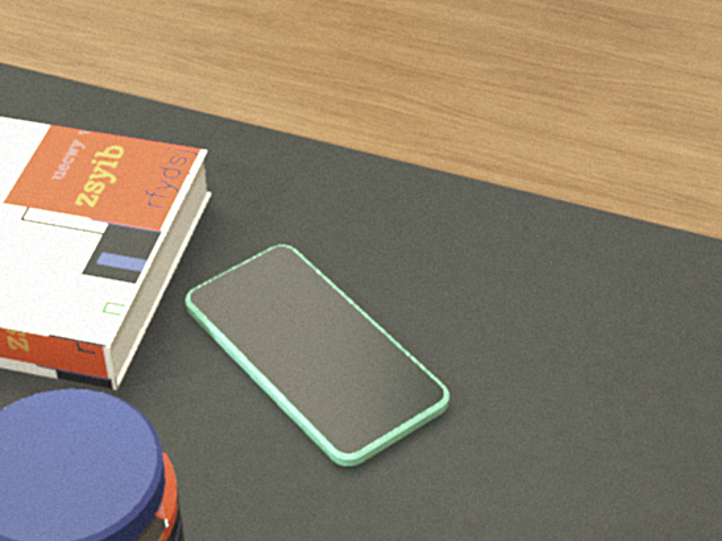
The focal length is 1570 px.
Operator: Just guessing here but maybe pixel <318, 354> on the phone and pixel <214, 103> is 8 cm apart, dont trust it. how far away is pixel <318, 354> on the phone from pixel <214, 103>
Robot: Roughly 152.3 cm.
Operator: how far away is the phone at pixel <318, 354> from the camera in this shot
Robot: Roughly 78.6 cm.
